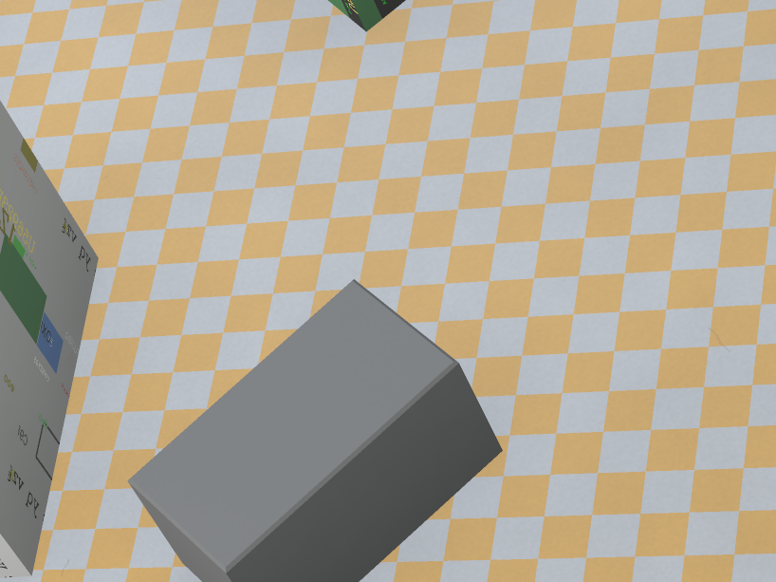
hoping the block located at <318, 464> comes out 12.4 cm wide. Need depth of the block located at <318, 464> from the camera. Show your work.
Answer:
True size ≈ 3.9 cm
Edge pixels: (243, 378), (396, 546)
Size in pixels = √((396 − 243)² + (546 − 378)²) = 227 px
Focal length ≈ 3200 px
Distance from the camera = focal length × true size ÷ size in pixels = 3200 × 3.9 ÷ 227 = 55.0 cm
